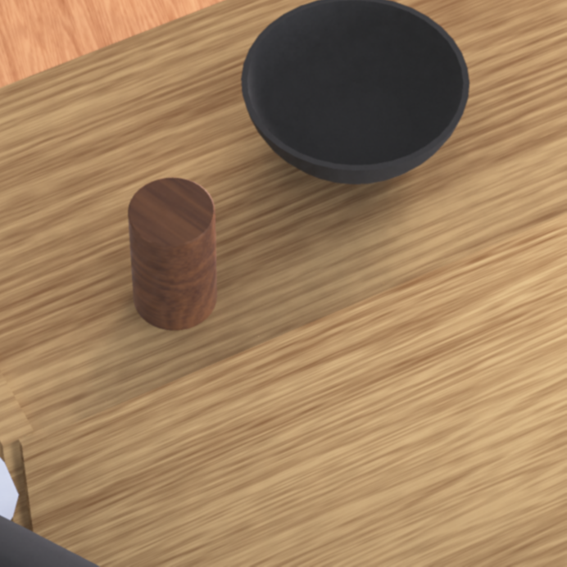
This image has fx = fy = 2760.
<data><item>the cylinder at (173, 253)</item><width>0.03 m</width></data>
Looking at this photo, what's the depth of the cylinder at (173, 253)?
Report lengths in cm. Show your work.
True size = 3.0 cm (from the question)
Edges: (130, 255), (215, 252)
Apparent size = √((215 - 130)² + (255 - 252)²) = 85 px
Depth = focal length · true size / apparent size = 2760 · 3.0 / 85 = 97.4 cm
